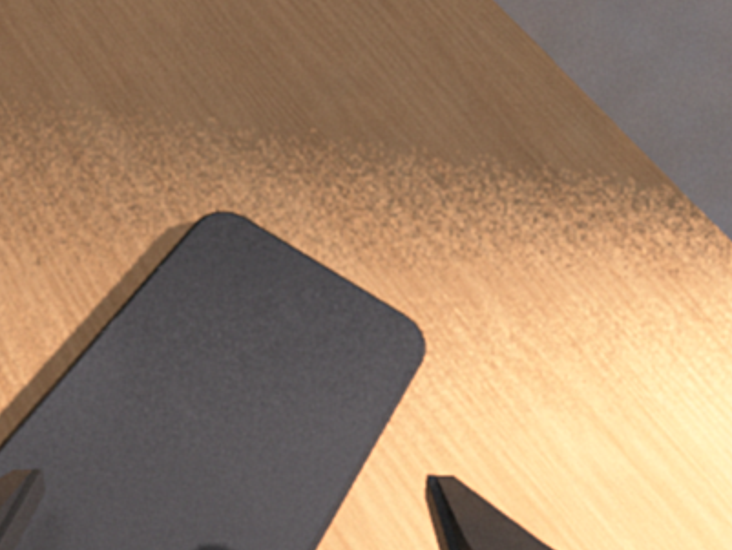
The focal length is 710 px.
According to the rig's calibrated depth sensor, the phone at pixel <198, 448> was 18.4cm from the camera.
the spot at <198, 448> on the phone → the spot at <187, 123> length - 12.2cm
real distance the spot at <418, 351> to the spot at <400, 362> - 0.7cm
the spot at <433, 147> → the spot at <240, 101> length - 7.4cm
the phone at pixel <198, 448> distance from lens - 18.4cm
